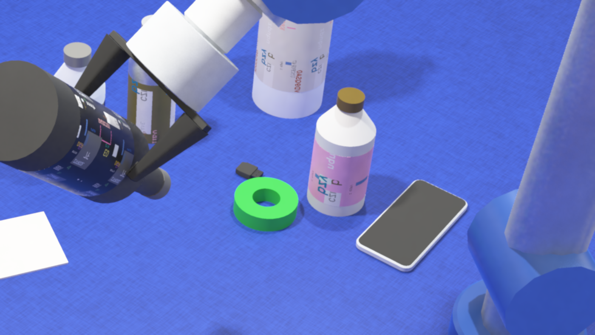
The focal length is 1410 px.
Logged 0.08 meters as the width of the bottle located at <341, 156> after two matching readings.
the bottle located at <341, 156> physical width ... 0.08 meters
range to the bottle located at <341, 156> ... 1.89 meters
